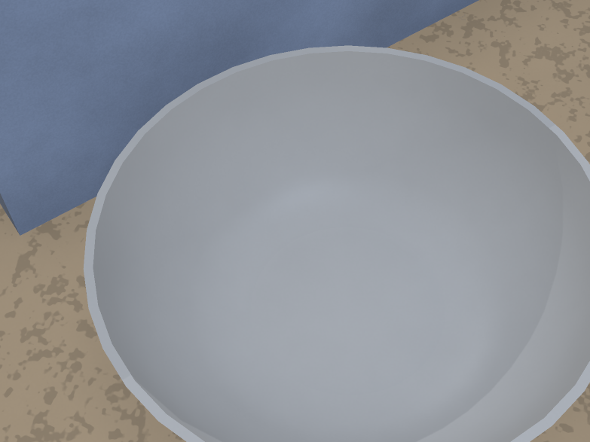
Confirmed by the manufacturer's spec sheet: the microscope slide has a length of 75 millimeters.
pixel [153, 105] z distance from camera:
352 millimeters
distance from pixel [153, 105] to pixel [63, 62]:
48 millimeters
